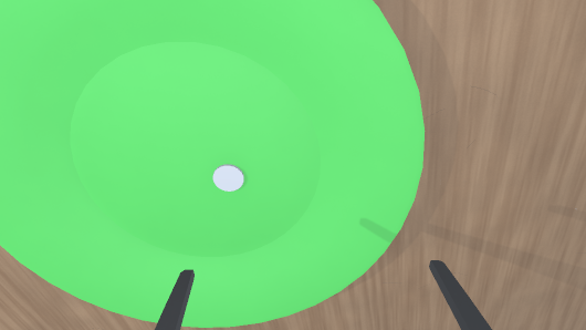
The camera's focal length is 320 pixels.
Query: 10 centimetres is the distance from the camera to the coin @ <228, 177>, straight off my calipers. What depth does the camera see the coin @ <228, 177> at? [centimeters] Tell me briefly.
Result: 10 cm, going by the figure you gave.
